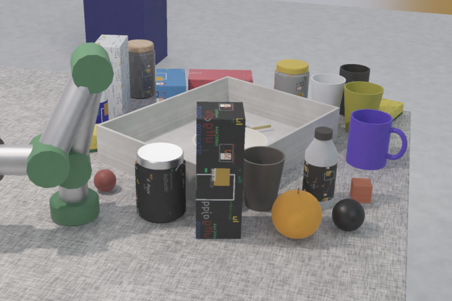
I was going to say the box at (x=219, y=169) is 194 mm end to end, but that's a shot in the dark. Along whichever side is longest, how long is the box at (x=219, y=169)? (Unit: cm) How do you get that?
Depth: about 101.5 cm
Edge pixels: (220, 238), (221, 102)
Size in the image = sqrt((221 - 220)^2 + (238 - 102)^2) = 136 px
Focal length: about 650 px
True size = depth * size in the image / focal length = 101.5 * 136 / 650 = 21.2 cm
